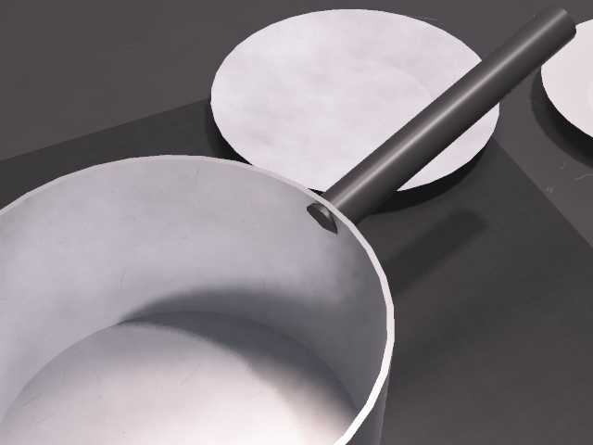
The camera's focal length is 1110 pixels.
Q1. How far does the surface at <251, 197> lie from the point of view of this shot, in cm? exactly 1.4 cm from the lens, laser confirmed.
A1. Roughly 54.2 cm. The 1.4 cm figure must have the wrong number or unit.

